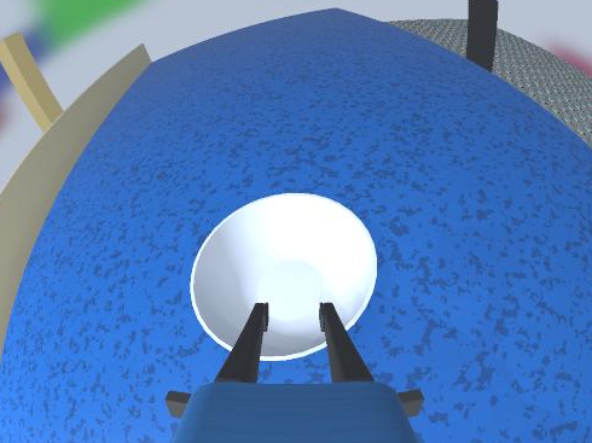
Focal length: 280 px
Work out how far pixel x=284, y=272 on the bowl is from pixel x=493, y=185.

approximately 26.5 centimeters

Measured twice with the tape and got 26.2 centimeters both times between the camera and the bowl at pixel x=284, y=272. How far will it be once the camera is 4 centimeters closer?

22.2 centimeters

